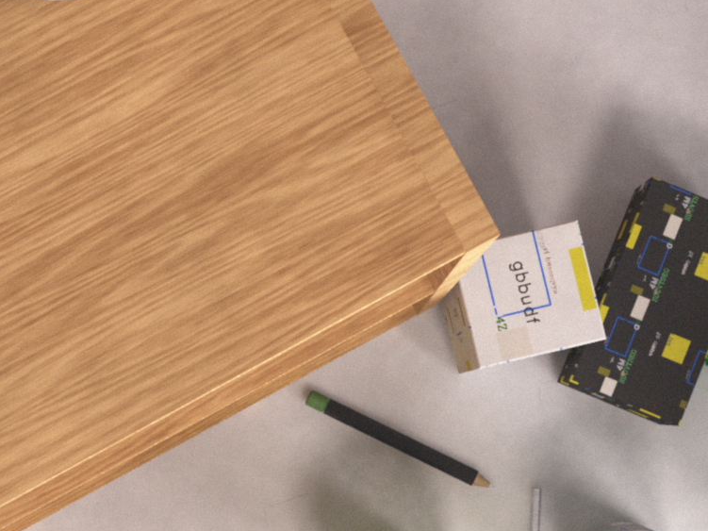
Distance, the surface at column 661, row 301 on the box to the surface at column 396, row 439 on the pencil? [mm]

184 millimetres

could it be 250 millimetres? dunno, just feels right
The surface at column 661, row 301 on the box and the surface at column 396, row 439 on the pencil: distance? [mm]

184 millimetres

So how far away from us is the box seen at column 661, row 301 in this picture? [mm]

1196 millimetres

